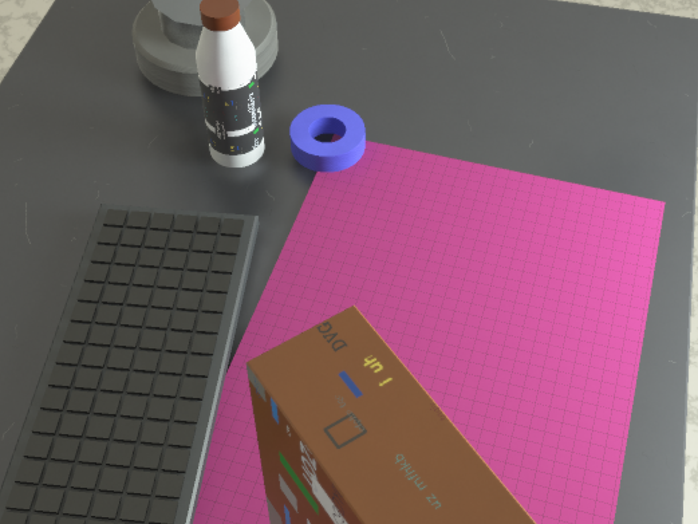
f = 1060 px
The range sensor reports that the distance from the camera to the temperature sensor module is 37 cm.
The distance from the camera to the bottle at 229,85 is 84 cm.
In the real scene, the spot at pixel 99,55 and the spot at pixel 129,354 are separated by 36.4 cm, point to point.
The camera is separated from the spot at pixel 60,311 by 81.5 cm.
